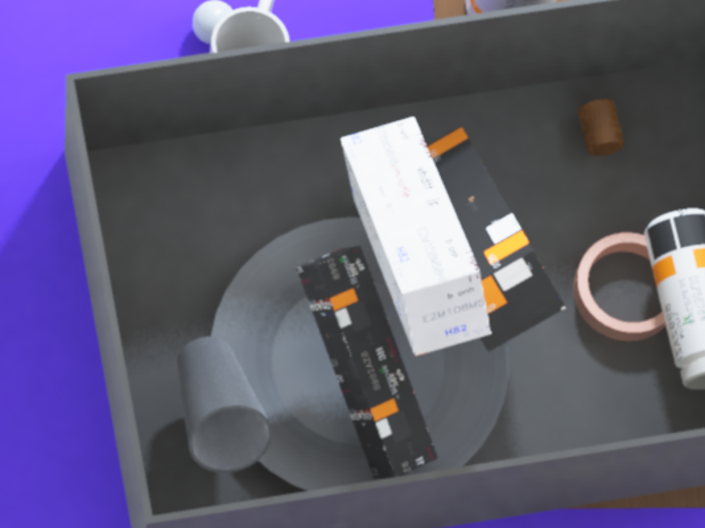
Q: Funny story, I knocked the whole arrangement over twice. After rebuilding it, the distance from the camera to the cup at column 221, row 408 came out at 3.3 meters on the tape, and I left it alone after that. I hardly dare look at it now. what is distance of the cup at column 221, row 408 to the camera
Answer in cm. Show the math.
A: Distance from the camera ≈ 330.0 cm (given)
Answer: 330.0 cm
